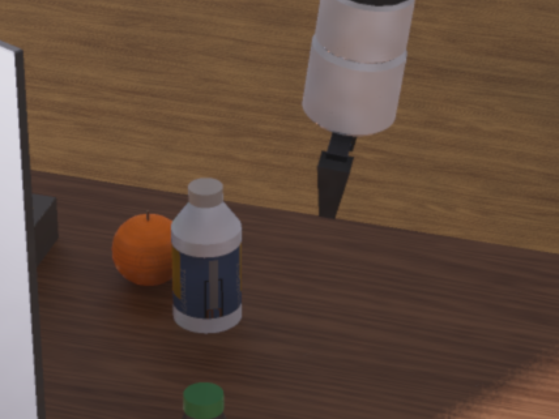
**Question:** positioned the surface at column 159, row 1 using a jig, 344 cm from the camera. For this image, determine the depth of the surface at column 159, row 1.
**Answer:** 344 cm.

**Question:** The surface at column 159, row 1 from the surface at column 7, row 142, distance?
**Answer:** 232 cm.

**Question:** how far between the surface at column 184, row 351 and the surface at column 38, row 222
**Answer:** 16 cm.

